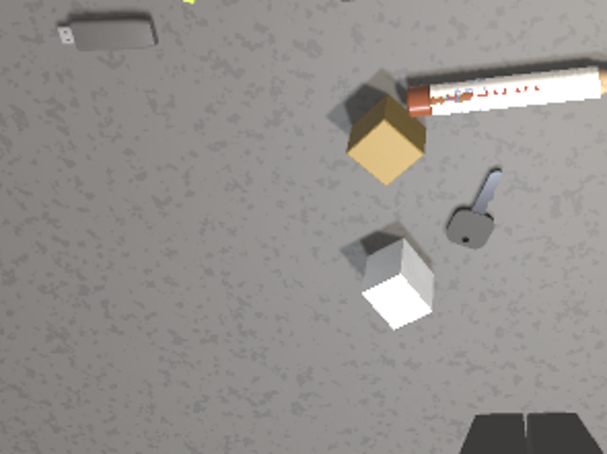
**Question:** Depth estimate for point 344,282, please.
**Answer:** 497 mm

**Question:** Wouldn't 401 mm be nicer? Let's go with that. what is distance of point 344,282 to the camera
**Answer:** 497 mm

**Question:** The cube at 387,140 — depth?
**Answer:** 411 mm

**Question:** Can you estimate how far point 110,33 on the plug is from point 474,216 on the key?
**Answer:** 193 mm

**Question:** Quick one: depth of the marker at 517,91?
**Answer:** 400 mm

